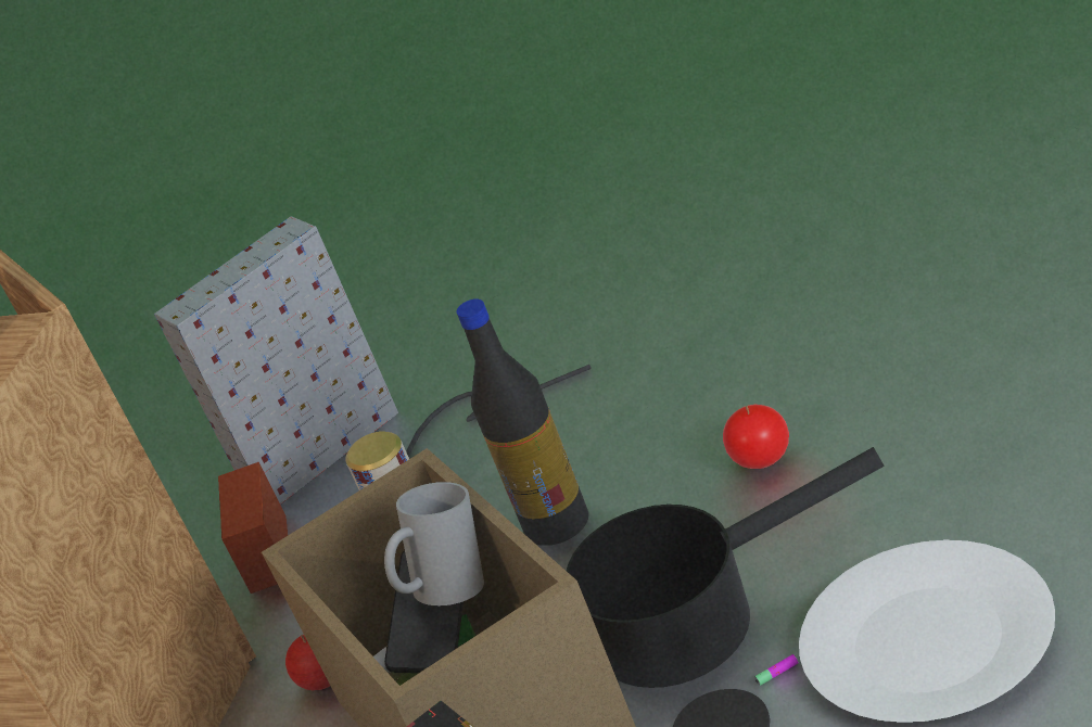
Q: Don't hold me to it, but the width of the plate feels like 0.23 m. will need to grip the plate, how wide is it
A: 0.24 m.
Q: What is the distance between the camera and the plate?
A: 2.03 m.
